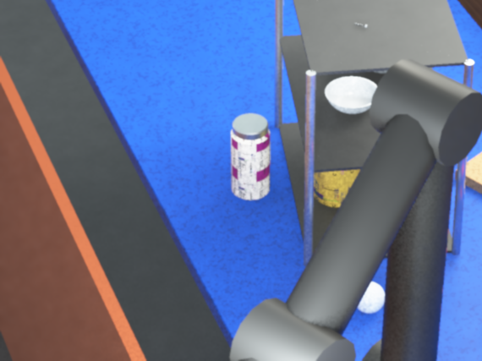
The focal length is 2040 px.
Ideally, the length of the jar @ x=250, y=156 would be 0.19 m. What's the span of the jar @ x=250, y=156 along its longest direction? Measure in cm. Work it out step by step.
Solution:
Distance: about 345.5 cm
Edge pixels: (250, 113), (250, 199)
Apparent span = 199 - 113 = 86 px
Actual span = distance * apparent span / focal length = 345.5 * 86 / 2040 = 14.6 cm
